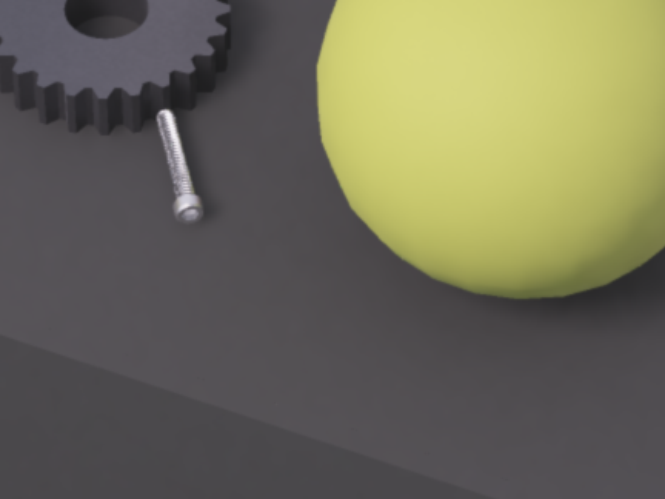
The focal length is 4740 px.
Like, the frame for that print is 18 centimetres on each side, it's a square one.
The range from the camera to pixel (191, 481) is 73.1 centimetres.
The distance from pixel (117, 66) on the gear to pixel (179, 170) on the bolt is 2.1 centimetres.
